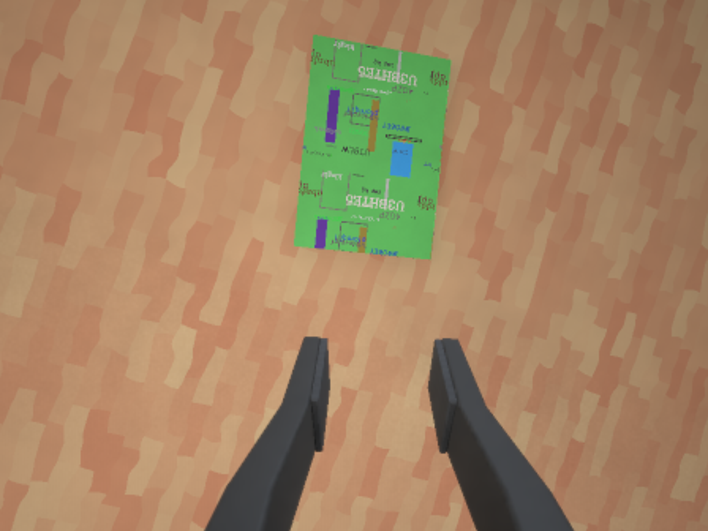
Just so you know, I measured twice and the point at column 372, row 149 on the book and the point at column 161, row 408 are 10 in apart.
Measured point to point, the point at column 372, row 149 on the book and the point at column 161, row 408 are 10 in apart.
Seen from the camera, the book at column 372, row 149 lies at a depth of 11 in.
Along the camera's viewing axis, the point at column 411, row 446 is 12 in out.
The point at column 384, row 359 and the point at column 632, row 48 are 14 in apart.
